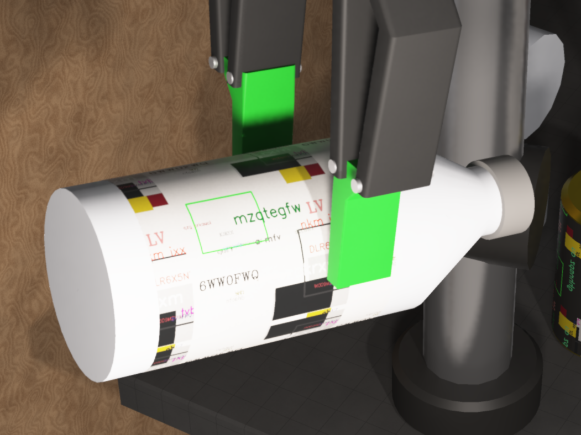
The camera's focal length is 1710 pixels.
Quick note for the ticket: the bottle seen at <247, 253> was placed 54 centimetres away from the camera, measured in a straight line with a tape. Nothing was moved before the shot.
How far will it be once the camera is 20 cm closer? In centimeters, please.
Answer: 34 cm
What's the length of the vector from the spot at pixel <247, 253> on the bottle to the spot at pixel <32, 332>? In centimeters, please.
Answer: 79.4 cm
